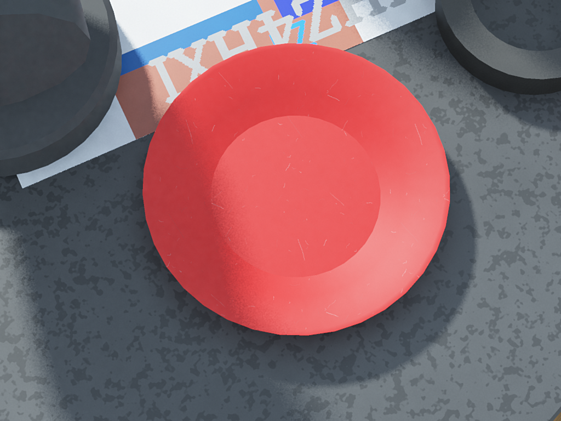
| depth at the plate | 32.9 in |
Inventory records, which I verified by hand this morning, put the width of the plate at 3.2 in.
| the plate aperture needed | 3.2 in |
